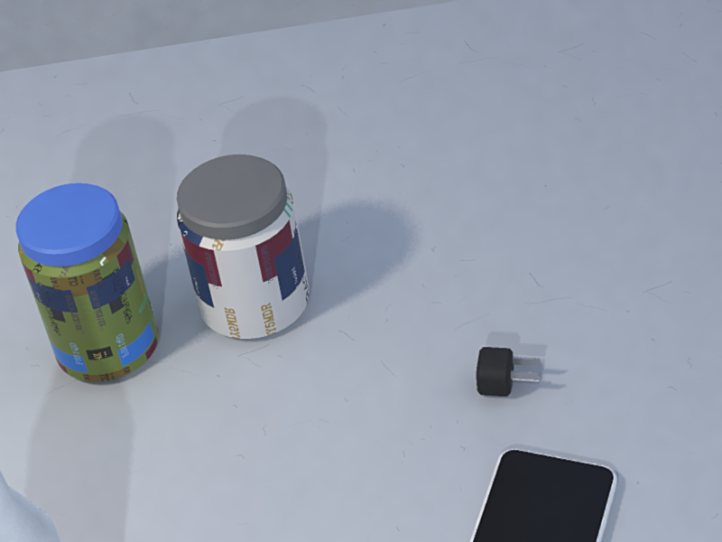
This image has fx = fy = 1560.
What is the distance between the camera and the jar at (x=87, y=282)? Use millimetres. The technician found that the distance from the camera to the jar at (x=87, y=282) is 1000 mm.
1000
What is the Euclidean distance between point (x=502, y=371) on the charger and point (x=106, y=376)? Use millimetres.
269
